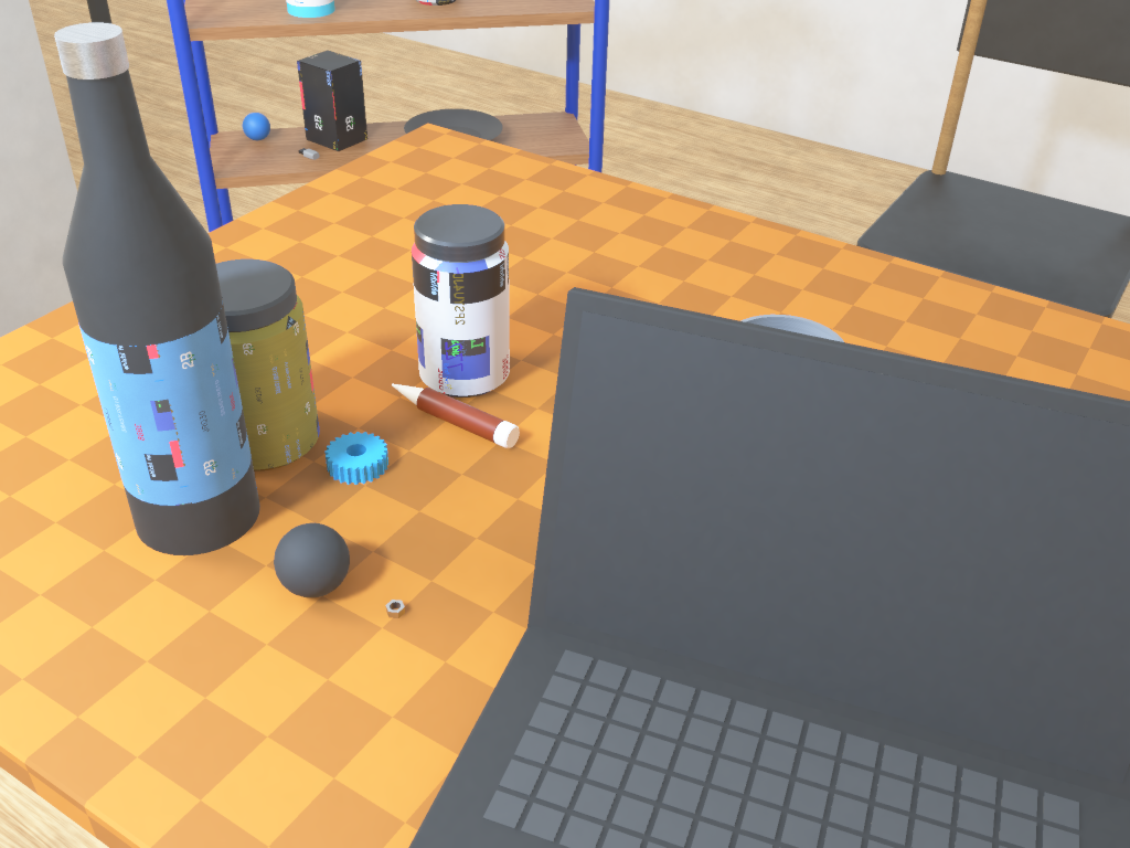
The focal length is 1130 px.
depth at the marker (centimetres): 77.7
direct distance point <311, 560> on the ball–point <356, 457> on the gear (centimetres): 12.3
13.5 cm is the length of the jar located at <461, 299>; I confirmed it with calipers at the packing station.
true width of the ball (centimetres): 4.1
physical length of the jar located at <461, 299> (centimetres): 13.5
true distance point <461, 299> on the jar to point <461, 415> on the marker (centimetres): 8
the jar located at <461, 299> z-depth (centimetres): 76.2
